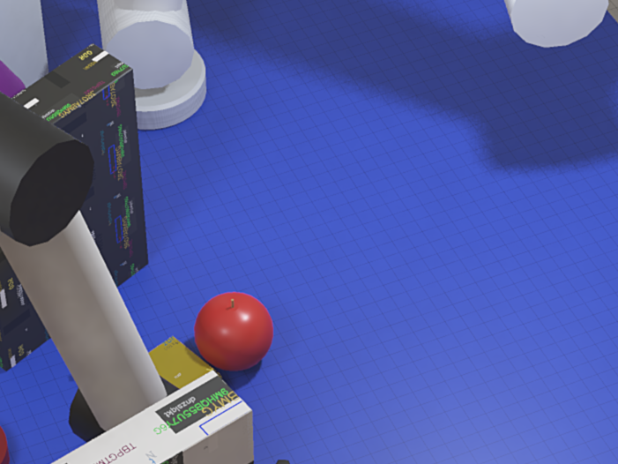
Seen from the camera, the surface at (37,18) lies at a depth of 2.31 metres.
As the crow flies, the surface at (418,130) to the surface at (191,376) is 0.45 metres.
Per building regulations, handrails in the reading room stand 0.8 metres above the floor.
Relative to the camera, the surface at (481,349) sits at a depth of 2.12 metres.
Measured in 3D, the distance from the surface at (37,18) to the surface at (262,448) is 0.58 metres.
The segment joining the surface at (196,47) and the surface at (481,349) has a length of 0.55 metres.
